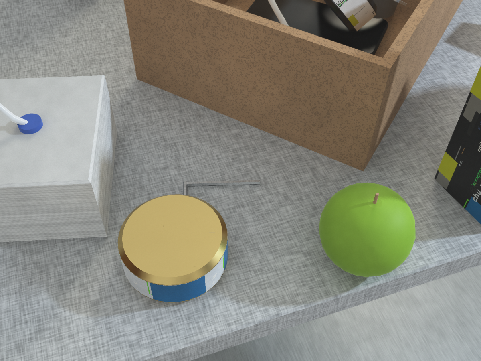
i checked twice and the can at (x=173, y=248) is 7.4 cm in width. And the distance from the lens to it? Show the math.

Physical size ≈ 7.4 cm (your figure)
Edges: (118, 249), (227, 247)
Size in pixels = √((227 - 118)² + (249 - 247)²) = 109 px
Focal length ≈ 570 px
Depth = focal length · physical size / size in pixels = 570 · 7.4 / 109 = 38.7 cm
